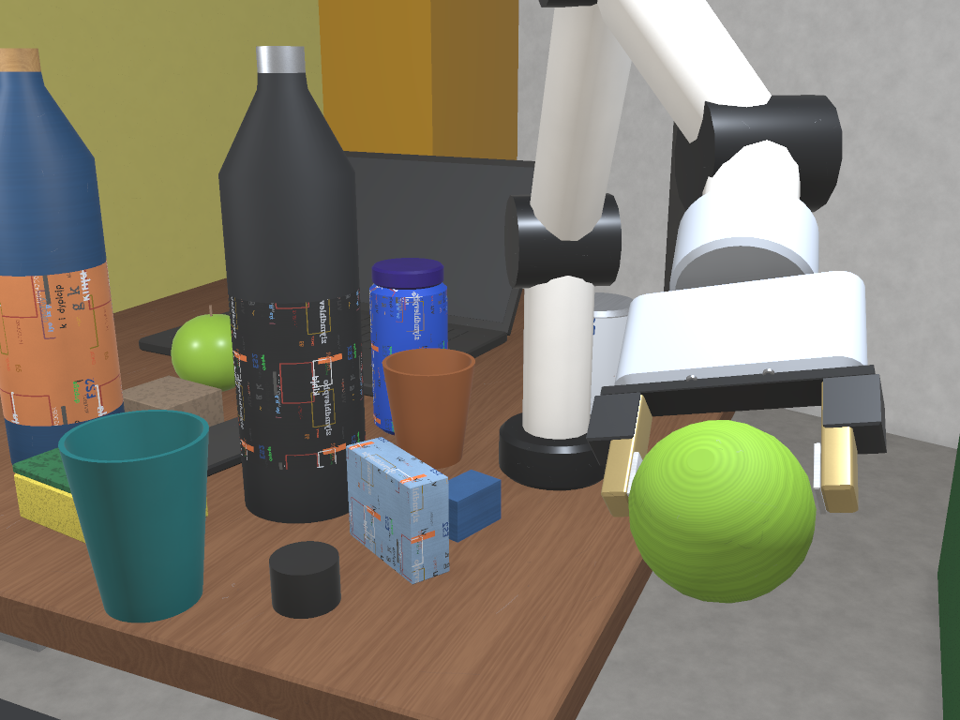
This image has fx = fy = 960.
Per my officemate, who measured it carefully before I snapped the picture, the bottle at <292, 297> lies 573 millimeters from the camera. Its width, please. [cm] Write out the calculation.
Depth ≈ 57.3 cm (as stated)
Edge pixels: (227, 287), (359, 280)
Size in the image = √((359 − 227)² + (287 − 280)²) = 132 px
True size = depth × size in the image ÷ focal length = 57.3 × 132 ÷ 960 = 7.9 cm
